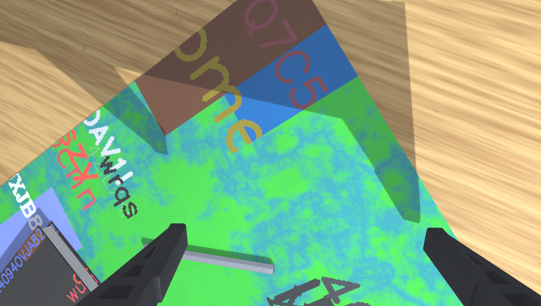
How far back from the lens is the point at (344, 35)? Relative to the camera, the point at (344, 35) sits at a depth of 0.136 meters.
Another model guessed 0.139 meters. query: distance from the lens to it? The camera is separated from the point at (344, 35) by 0.136 meters.
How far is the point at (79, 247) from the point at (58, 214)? As the crow flies, the point at (79, 247) to the point at (58, 214) is 0.024 meters.
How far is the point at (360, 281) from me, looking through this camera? The depth of the point at (360, 281) is 0.141 meters.
